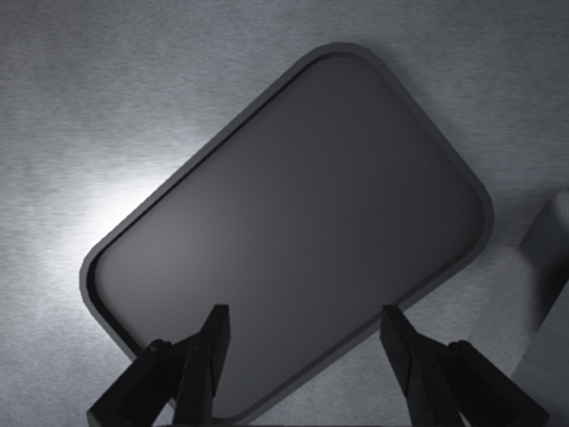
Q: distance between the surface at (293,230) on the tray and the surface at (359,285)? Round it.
About 0.07 m
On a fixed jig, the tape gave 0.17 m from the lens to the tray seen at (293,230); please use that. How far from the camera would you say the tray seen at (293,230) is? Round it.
0.17 m
